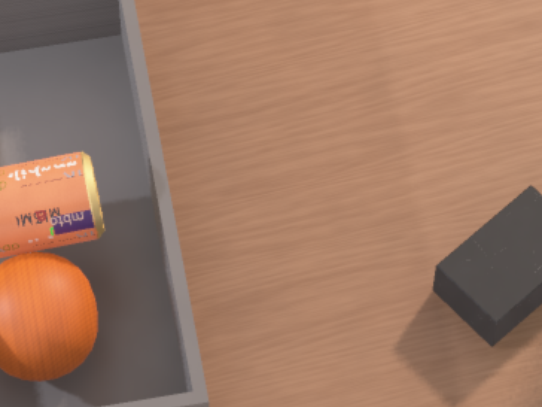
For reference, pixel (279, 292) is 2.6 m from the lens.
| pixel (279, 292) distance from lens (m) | 2.6 |
